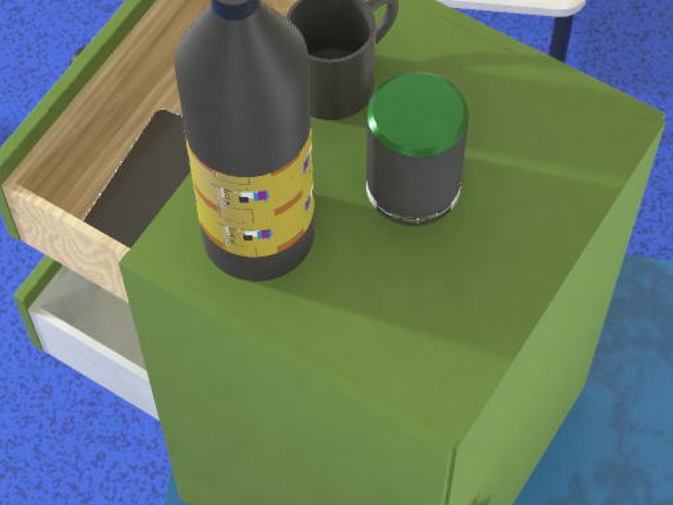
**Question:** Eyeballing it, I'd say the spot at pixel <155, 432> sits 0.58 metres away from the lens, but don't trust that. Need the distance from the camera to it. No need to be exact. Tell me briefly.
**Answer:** Roughly 2.66 metres from the viewpoint.

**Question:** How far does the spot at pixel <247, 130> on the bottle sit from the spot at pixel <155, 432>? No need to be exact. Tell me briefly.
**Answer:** roughly 1.64 metres

